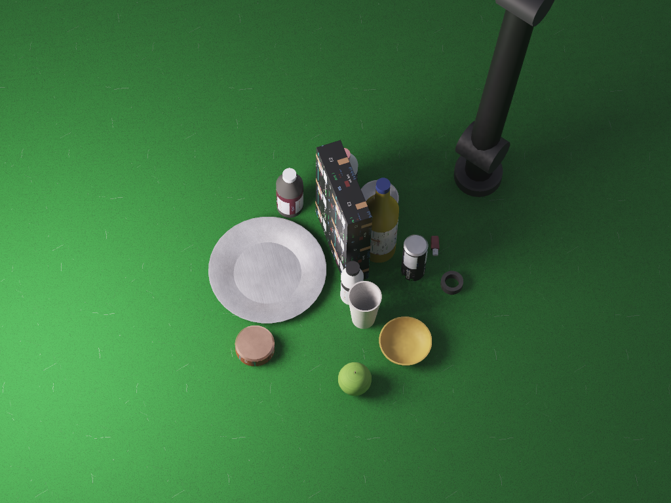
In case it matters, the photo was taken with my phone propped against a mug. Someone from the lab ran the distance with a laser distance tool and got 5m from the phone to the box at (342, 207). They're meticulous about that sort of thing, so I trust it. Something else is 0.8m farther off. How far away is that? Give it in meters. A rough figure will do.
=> 5.8m
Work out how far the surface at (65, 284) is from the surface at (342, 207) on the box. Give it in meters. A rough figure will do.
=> 0.8m
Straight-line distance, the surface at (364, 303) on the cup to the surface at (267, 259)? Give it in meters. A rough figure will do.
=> 0.3m
